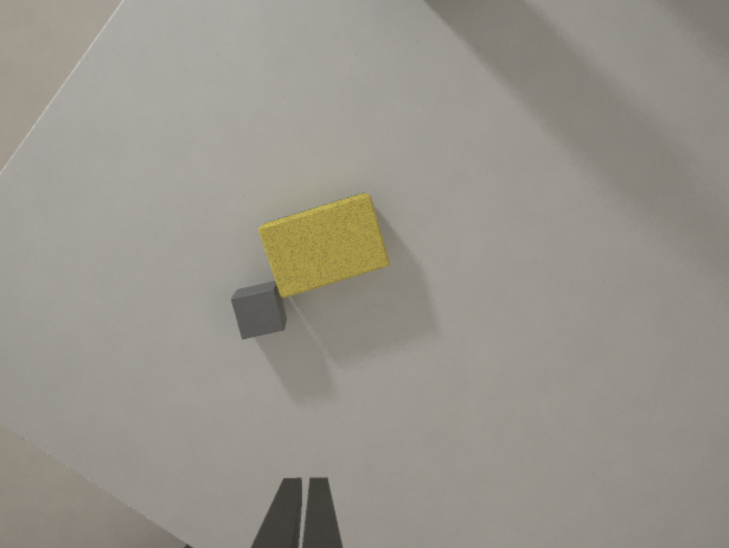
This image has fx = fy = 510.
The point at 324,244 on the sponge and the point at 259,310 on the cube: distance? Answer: Around 79 mm.
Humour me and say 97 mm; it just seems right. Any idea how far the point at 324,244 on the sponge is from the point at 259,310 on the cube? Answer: Around 79 mm.
